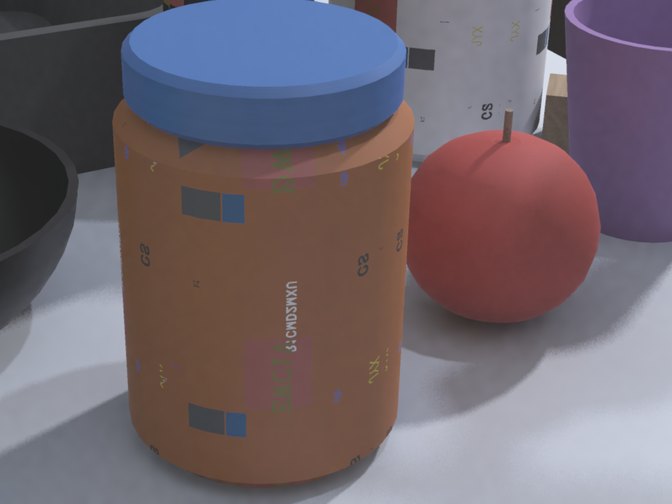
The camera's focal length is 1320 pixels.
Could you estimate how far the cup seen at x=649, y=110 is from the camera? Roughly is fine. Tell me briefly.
Roughly 0.44 metres.
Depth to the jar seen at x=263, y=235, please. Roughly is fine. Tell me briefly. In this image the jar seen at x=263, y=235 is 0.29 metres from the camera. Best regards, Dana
0.29 metres from the camera.
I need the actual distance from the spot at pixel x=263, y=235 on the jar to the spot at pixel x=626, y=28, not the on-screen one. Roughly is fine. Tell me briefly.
I get 0.23 metres.
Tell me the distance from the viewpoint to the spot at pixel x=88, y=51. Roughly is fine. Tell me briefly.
0.47 metres from the camera.
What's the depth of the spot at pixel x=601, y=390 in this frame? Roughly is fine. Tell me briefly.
Depth: 0.37 metres.
